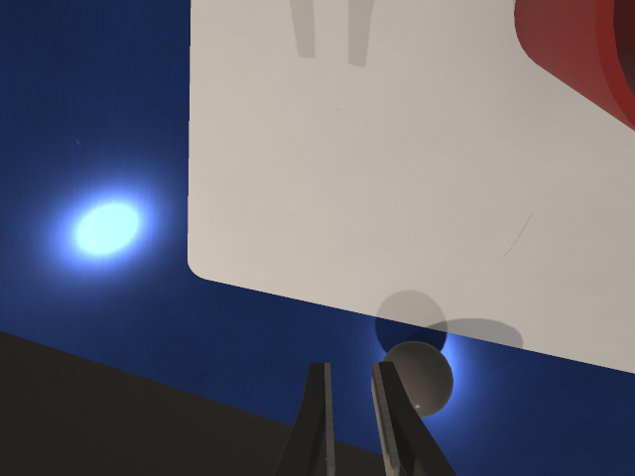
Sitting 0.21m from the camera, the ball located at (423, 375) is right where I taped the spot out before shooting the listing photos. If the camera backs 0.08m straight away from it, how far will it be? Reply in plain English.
It works out to 0.29m.
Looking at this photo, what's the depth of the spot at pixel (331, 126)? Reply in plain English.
0.197m from the camera.
